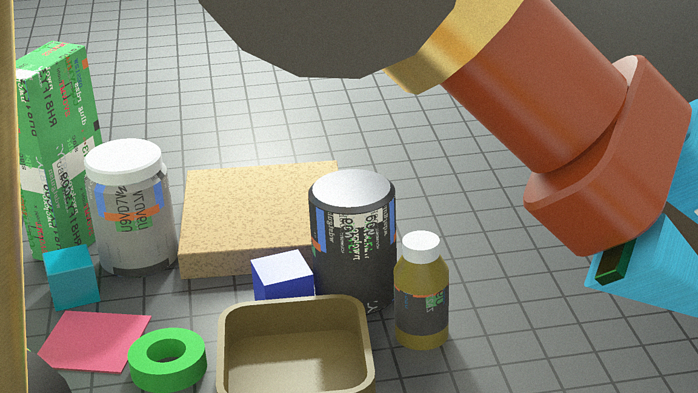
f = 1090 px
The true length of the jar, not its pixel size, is 12.7 cm.
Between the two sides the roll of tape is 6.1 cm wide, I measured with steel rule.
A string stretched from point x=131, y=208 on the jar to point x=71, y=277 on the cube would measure 8 cm.
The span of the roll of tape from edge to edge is 6.1 cm.
